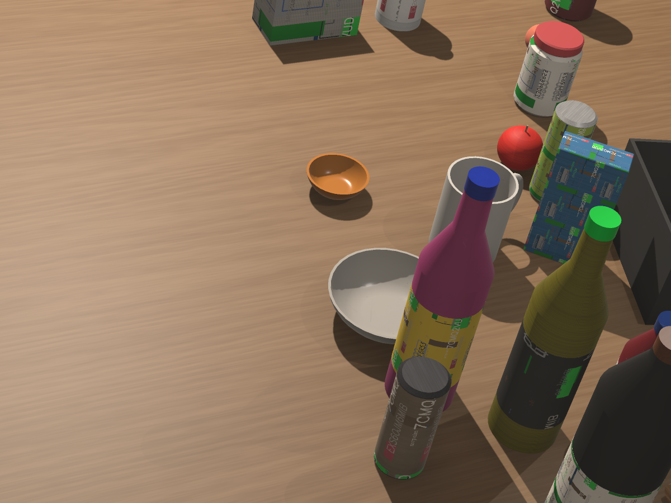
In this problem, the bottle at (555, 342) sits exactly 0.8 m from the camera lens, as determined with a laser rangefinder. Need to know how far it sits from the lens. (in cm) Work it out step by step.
Depth = 80.0 cm (as stated)
No estimate is needed, so the answer is 80.0 cm.
